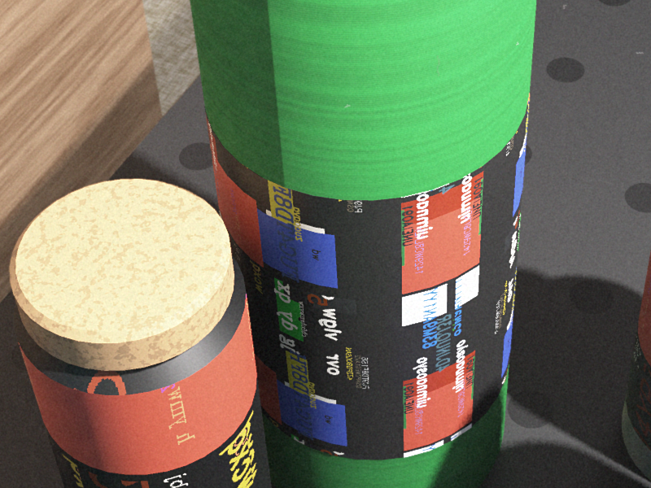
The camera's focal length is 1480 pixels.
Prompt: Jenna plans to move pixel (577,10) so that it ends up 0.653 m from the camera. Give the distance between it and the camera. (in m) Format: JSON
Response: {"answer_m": 0.662}

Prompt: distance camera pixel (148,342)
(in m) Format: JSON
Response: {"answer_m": 0.368}

